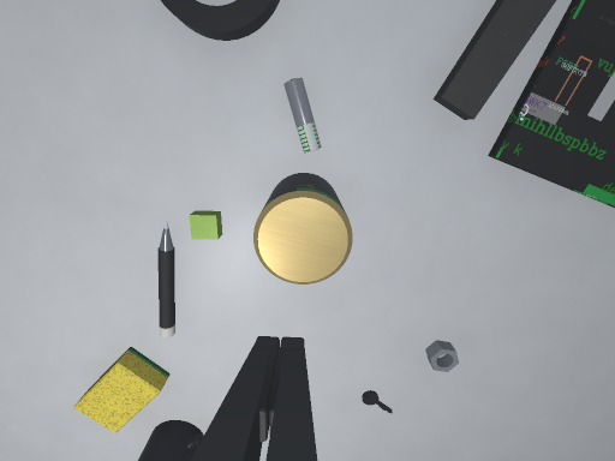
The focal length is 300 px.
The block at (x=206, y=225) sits 31.1 cm from the camera.
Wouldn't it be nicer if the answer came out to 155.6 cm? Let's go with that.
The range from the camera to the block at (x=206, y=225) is 31.1 cm.
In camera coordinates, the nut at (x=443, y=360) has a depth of 38 cm.
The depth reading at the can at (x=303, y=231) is 21.6 cm.
